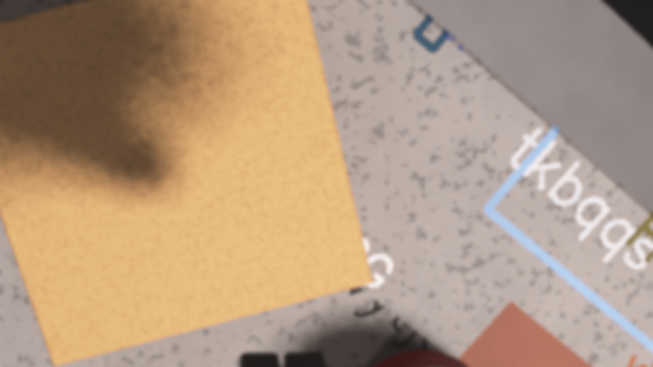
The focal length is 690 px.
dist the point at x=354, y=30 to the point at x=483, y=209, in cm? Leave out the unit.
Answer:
7.4
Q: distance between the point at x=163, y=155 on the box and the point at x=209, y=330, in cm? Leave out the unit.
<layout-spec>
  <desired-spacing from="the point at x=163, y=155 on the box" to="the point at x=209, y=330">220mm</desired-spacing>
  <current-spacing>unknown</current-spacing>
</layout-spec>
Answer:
6.8
